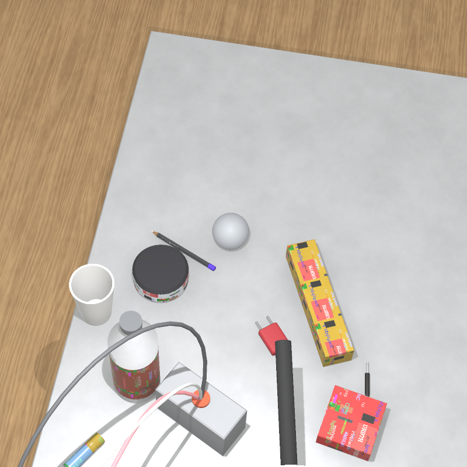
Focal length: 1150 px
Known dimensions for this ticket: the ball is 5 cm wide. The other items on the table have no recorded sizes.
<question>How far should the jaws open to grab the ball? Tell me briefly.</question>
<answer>The true width of the ball is 5 cm.</answer>
